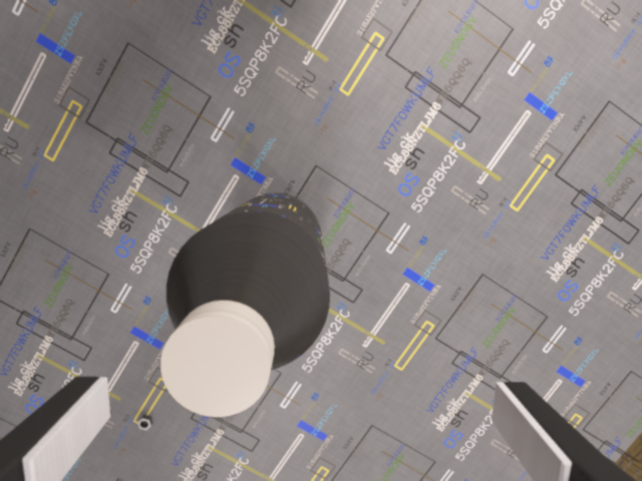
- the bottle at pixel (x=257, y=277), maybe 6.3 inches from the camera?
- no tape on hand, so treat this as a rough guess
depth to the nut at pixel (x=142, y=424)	13.1 inches.
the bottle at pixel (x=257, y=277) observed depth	5.6 inches.
